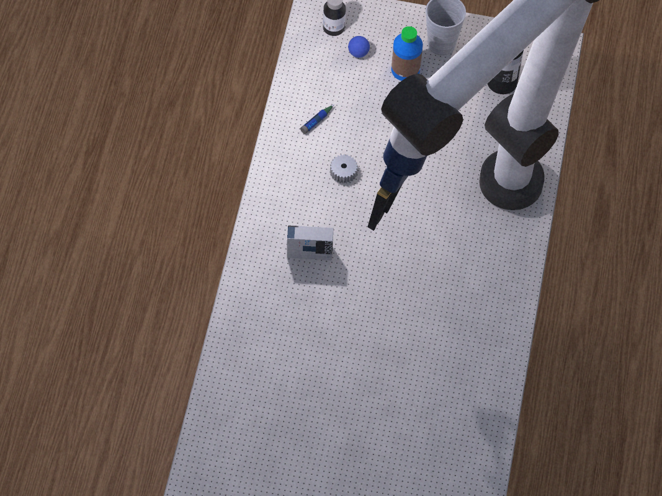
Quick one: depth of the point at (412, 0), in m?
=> 4.74
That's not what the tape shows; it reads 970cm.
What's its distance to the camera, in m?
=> 9.7
